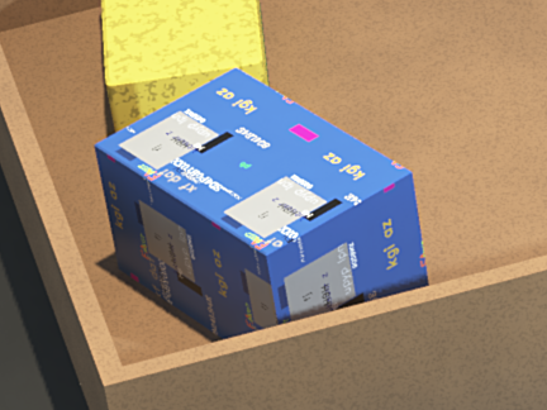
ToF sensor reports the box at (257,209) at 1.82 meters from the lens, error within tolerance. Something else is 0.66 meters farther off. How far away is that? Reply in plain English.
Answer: It works out to 2.48 meters.
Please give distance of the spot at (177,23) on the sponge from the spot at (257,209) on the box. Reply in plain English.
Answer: A string stretched from the spot at (177,23) on the sponge to the spot at (257,209) on the box would measure 0.2 meters.
